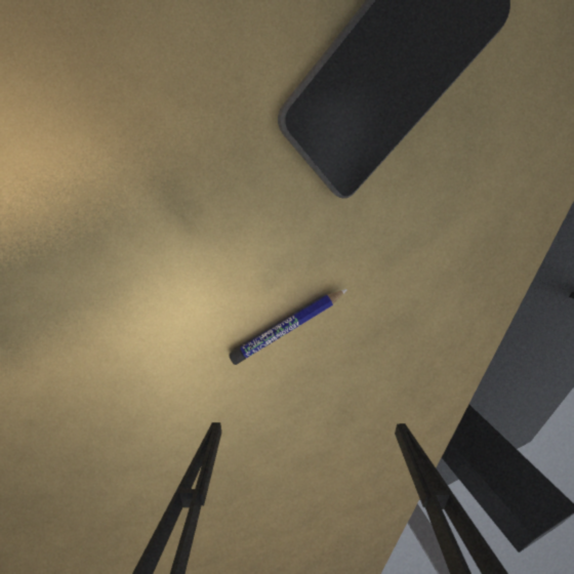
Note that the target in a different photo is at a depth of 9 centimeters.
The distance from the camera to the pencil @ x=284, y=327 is 22.8 centimeters.
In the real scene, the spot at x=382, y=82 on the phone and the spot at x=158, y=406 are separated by 27.7 centimeters, point to point.
